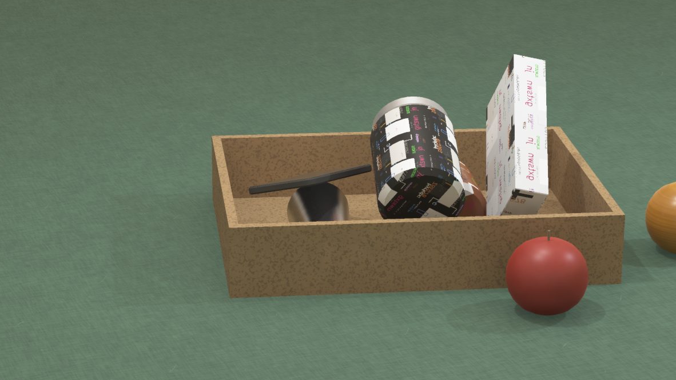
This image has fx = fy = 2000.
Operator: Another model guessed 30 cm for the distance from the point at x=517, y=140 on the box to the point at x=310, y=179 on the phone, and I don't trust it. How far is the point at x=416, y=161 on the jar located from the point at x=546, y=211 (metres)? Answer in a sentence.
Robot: That's roughly 0.29 m.
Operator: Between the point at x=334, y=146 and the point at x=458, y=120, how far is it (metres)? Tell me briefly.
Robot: 0.35 m or so.
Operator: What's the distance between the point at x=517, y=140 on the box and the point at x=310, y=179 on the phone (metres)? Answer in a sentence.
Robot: My estimate is 0.22 m.
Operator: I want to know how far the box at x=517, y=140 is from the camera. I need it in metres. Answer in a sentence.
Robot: That's 2.05 m.
